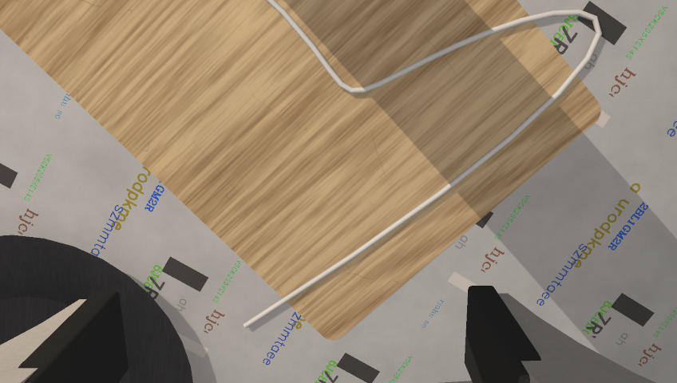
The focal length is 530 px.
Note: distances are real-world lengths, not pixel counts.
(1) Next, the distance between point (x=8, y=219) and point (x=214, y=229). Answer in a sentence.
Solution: My estimate is 6.1 inches.
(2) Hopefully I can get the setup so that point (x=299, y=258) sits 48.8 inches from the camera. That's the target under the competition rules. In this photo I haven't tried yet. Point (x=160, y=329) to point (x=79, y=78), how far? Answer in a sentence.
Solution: The distance is about 7.7 inches.
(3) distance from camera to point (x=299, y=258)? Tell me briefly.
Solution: Estimated at 16.3 inches.
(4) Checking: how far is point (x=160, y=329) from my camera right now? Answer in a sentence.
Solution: The depth is 16.2 inches.
